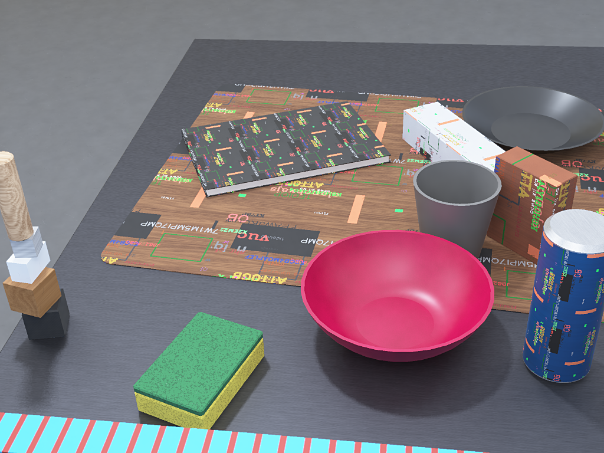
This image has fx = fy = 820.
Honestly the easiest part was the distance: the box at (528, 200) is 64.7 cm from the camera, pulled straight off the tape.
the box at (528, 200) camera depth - 64.7 cm
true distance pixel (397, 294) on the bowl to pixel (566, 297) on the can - 15.3 cm
